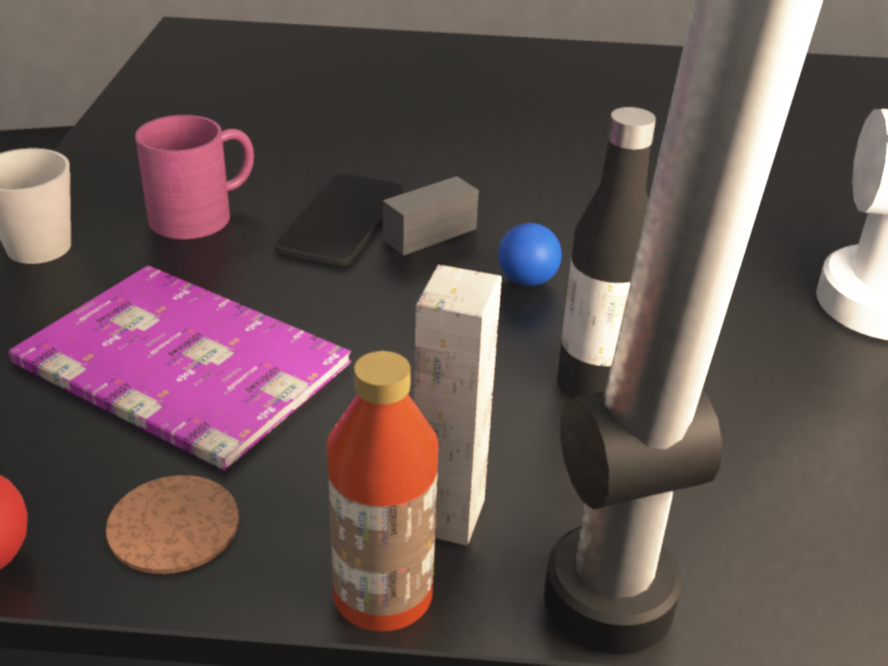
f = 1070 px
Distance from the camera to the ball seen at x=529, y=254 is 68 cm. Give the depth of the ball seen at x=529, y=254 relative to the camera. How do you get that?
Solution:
Distance from the camera = 68.0 cm (from the question)
No estimate is needed, so the answer is 68.0 cm.
